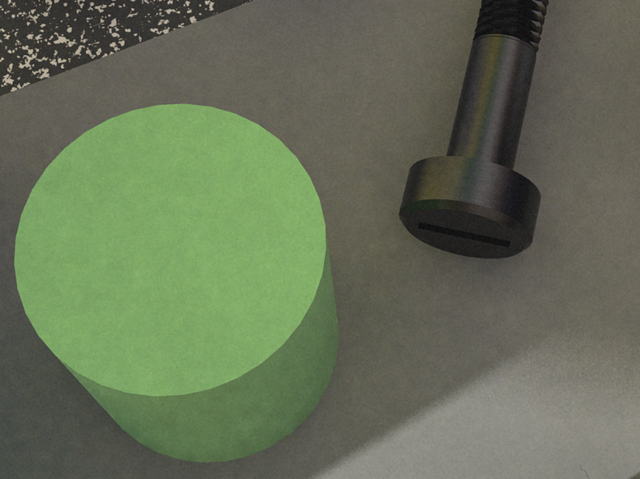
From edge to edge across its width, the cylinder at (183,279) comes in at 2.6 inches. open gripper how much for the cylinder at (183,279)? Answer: 2.6 inches
